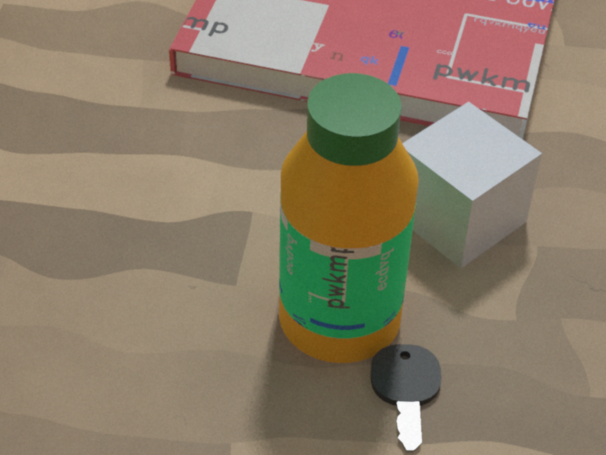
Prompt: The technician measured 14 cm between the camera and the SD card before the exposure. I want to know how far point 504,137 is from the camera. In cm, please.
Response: 50

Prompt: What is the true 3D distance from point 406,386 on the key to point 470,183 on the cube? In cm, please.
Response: 8

